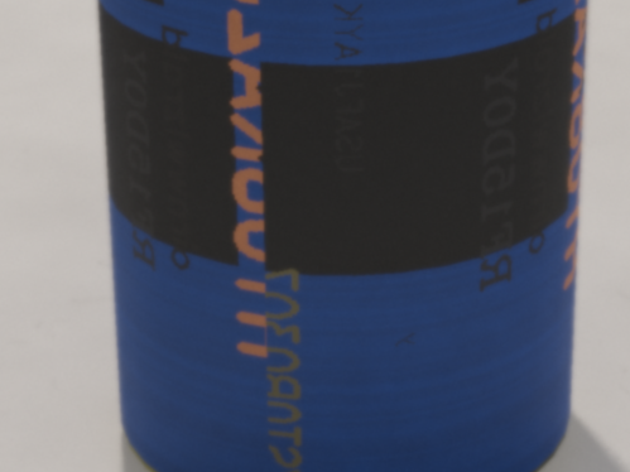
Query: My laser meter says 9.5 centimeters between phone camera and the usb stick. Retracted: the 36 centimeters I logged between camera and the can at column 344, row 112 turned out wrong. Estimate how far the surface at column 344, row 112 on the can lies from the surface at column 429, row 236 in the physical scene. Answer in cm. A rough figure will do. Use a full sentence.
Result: Between the surface at column 344, row 112 on the can and the surface at column 429, row 236, the distance is 2 centimeters.
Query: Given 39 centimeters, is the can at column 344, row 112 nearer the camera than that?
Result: Yes.
